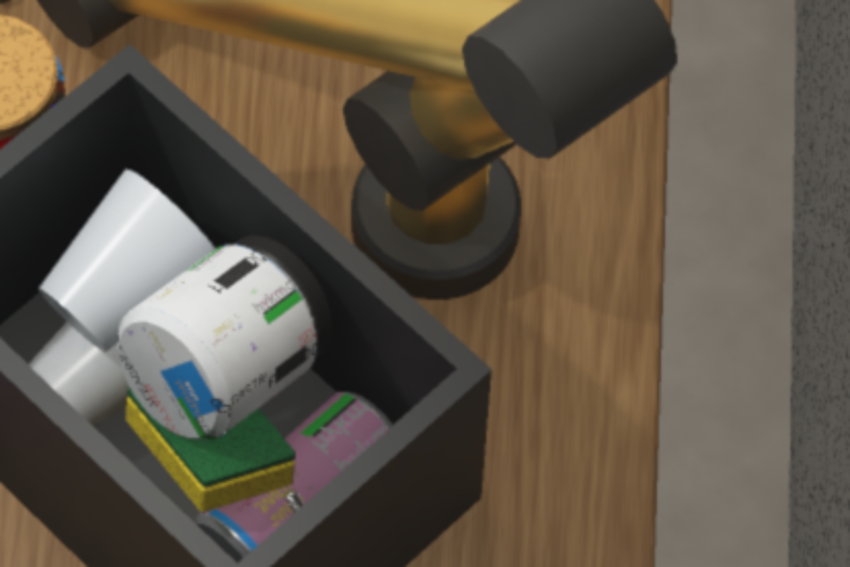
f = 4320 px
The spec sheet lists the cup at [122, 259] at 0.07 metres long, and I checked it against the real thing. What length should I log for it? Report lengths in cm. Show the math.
True size ≈ 7.0 cm, as given
No estimate is needed, so the answer is 7.0 cm.
